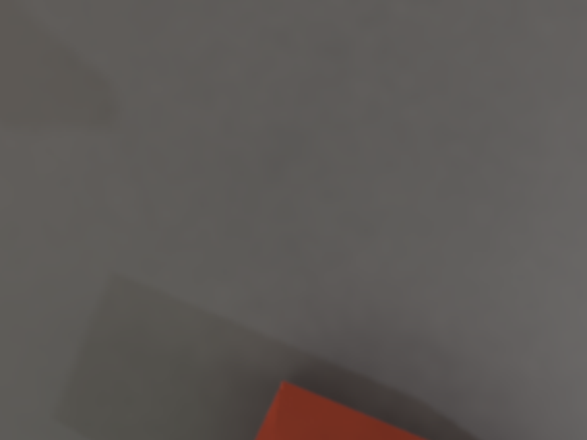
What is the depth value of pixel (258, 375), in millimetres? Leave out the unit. 231
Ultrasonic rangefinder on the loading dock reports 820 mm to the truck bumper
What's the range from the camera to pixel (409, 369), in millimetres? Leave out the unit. 227
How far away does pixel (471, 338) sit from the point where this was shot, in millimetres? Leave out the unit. 223
